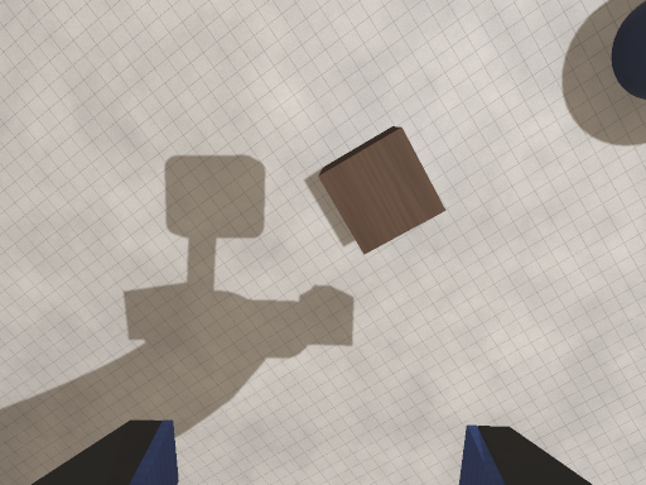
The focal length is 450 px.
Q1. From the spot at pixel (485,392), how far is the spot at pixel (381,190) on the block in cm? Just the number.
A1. 17.5

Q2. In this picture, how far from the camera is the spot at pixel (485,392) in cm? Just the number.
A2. 31.2

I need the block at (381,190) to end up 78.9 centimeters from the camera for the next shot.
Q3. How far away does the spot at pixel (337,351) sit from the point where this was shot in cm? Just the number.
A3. 31

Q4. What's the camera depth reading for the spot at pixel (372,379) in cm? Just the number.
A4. 31.4

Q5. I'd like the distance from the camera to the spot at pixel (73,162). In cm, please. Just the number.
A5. 28.5

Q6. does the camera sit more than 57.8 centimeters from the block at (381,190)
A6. No

